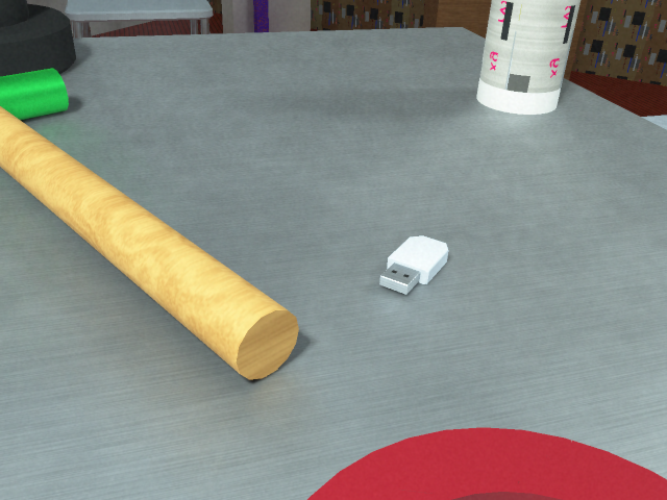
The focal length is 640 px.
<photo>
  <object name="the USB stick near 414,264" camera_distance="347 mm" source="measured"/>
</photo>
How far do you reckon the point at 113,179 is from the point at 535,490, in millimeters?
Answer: 351 mm
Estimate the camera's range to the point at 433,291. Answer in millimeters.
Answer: 343 mm
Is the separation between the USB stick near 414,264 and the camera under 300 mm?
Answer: nope
